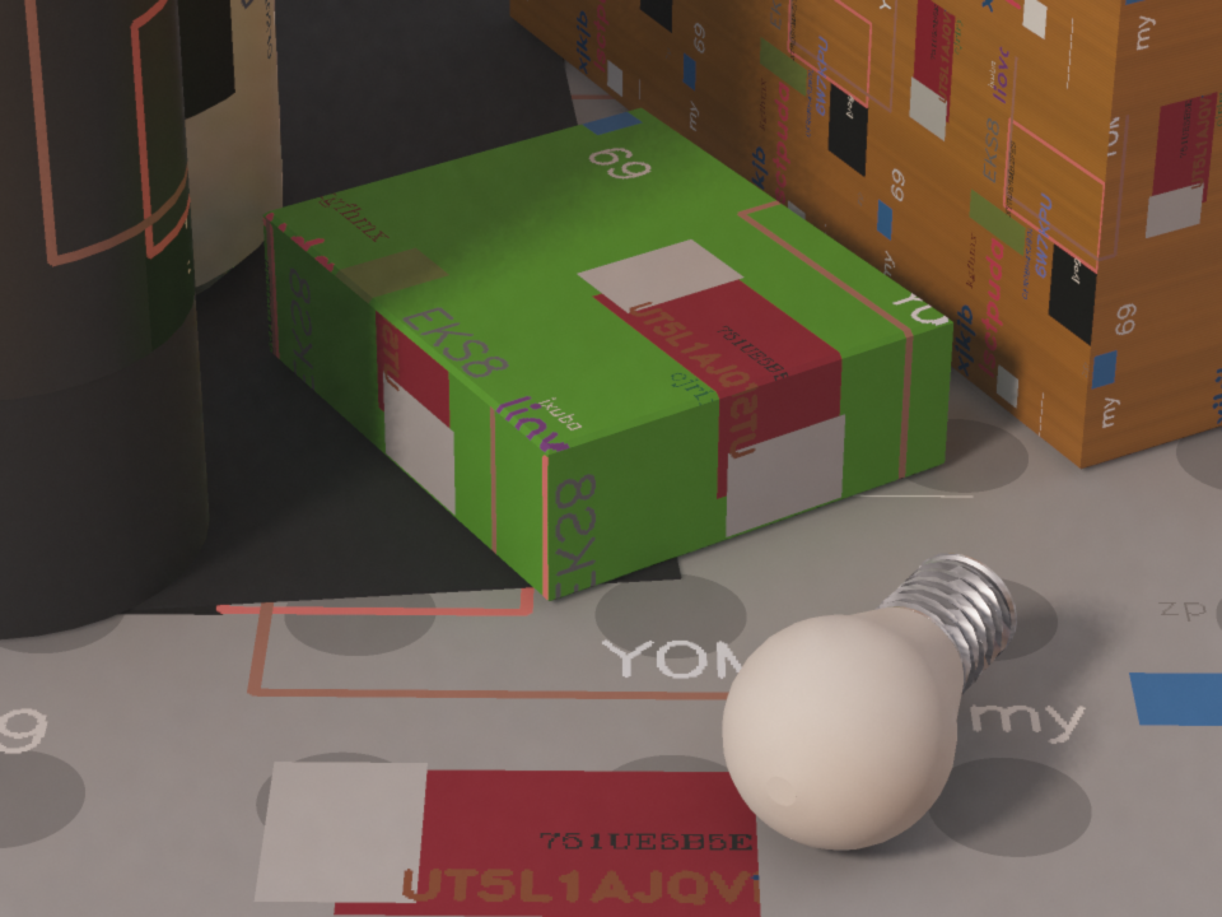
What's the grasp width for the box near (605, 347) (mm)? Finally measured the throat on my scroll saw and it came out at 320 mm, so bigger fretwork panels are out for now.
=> 87 mm
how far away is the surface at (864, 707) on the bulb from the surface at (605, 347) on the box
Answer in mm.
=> 98 mm
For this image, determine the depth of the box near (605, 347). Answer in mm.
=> 538 mm
